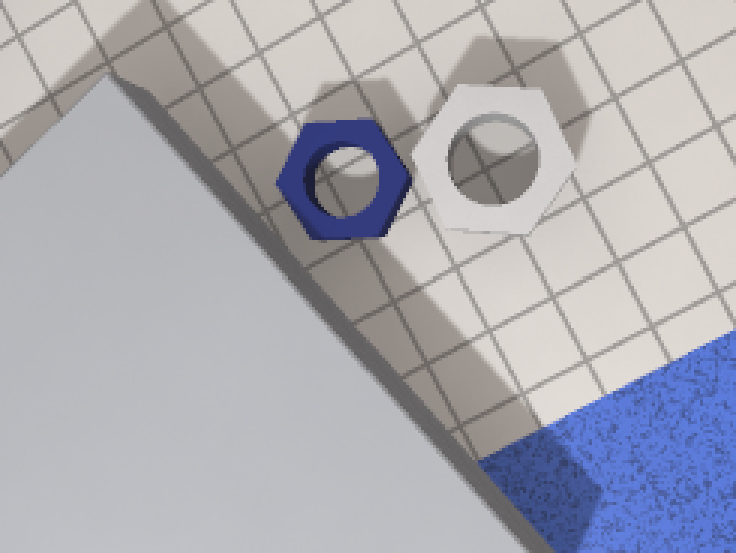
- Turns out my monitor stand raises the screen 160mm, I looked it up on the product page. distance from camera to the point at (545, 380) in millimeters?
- about 345mm
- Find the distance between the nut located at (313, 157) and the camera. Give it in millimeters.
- about 340mm
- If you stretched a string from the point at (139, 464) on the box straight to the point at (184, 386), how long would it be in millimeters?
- about 25mm
